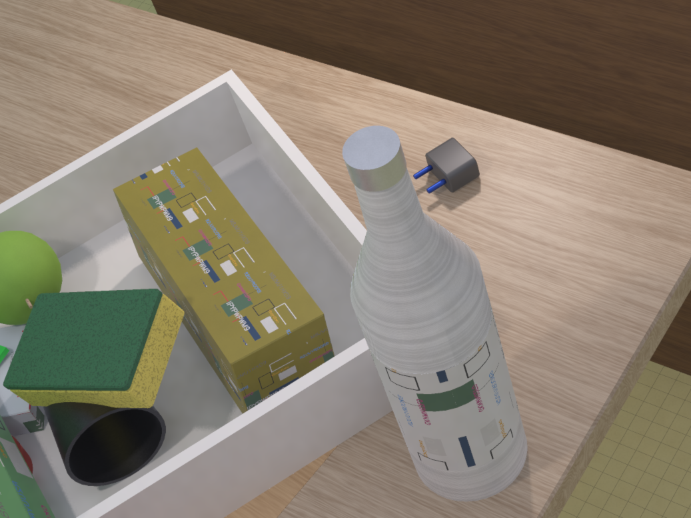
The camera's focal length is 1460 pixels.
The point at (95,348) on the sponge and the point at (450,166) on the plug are 0.309 meters apart.
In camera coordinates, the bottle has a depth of 0.804 meters.
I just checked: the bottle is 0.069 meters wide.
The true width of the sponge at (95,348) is 0.073 meters.
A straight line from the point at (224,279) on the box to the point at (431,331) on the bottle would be 0.225 meters long.
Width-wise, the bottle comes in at 0.069 meters.
